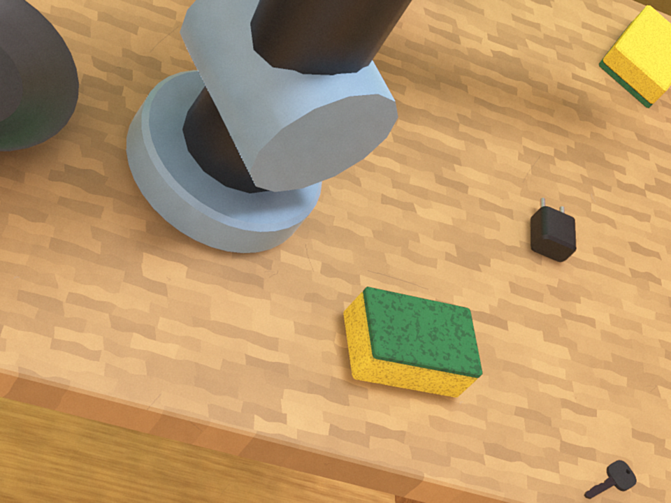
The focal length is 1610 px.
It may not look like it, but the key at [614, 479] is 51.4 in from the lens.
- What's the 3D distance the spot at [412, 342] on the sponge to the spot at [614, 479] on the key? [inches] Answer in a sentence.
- I get 8.6 in.
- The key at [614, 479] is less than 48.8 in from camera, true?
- no
